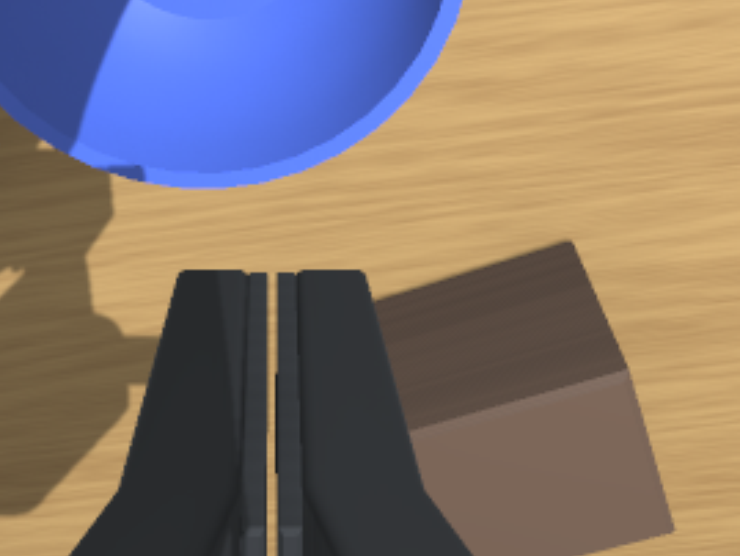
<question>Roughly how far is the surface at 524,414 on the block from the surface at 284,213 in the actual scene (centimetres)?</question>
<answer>approximately 6.1 cm</answer>
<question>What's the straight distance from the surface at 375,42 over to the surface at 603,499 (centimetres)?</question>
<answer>approximately 9.4 cm</answer>
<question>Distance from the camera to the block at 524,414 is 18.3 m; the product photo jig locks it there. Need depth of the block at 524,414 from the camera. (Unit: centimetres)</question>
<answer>I think there's been a mix-up: it looks like 18.3 cm, not 18.3 m.</answer>
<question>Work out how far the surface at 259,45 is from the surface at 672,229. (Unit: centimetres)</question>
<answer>approximately 9.5 cm</answer>
